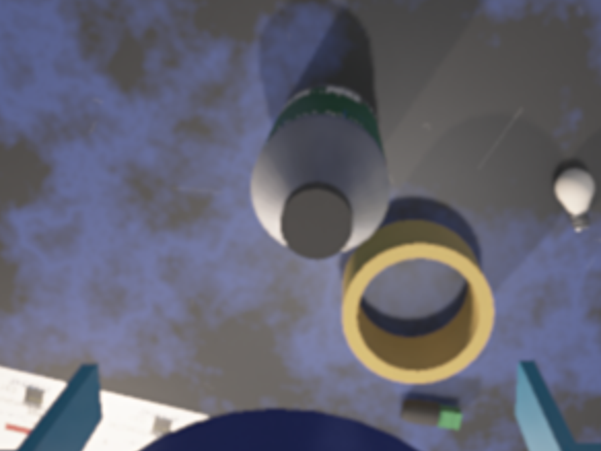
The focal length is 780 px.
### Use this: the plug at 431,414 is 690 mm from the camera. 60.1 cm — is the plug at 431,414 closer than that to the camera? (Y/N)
N

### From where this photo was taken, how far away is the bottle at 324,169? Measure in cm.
44 cm

